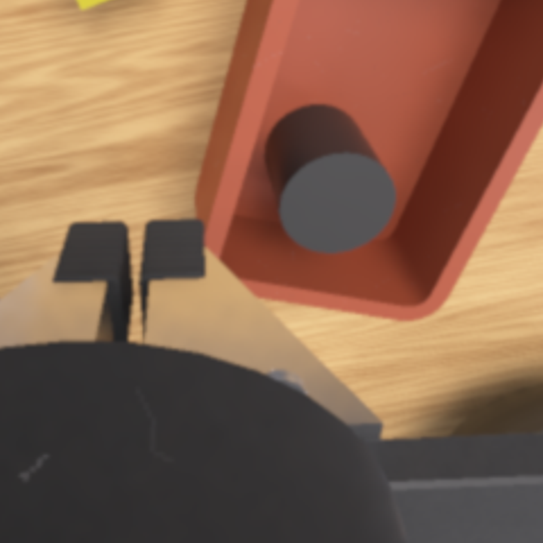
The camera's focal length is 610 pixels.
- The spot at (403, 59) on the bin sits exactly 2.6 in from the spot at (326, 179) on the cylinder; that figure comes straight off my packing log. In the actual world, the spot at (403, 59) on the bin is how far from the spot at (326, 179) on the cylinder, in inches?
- 2.6 in
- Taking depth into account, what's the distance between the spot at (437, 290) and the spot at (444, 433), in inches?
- 6.5 in
